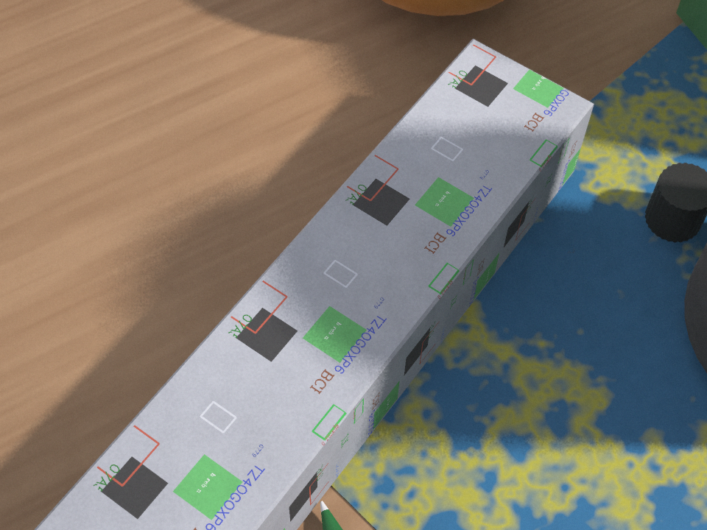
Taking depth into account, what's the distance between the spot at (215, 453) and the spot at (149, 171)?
12 centimetres.
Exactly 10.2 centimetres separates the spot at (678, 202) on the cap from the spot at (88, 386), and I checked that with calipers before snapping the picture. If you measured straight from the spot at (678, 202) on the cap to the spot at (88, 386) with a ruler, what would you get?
10.2 centimetres.
